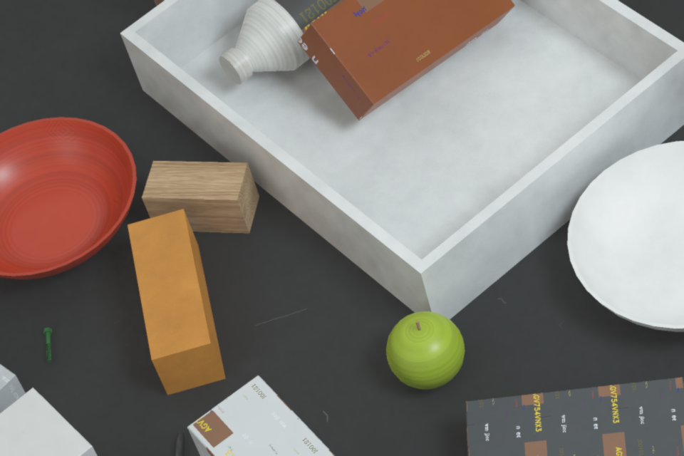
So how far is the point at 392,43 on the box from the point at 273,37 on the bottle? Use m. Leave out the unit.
0.12
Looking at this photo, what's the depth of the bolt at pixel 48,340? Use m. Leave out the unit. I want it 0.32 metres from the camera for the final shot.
1.79
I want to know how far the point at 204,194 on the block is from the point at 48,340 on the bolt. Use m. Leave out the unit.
0.18
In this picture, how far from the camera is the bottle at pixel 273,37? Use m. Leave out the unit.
1.88
